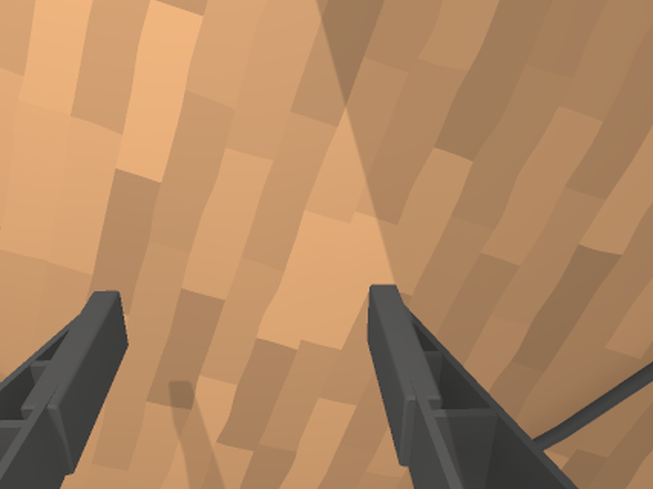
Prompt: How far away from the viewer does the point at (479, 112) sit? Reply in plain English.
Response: Maybe 0.148 metres.

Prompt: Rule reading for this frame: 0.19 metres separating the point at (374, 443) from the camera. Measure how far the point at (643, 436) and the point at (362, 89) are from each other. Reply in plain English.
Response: 0.158 metres

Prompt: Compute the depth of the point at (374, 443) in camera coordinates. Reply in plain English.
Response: It's 0.19 metres away.

